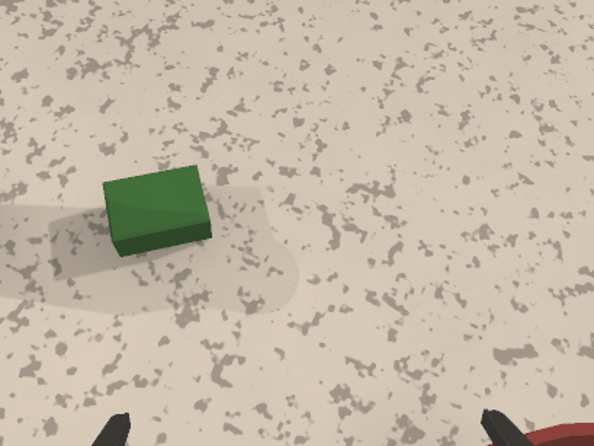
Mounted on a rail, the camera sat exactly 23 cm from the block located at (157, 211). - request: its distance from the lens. 23 cm.
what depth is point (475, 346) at 24.4 cm.
